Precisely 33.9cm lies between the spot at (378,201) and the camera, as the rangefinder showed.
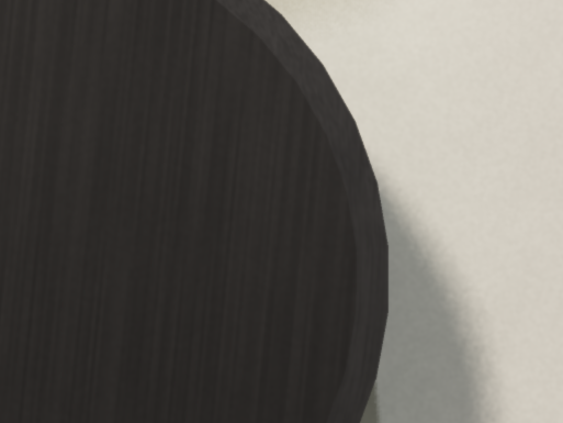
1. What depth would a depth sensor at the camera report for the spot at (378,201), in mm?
339
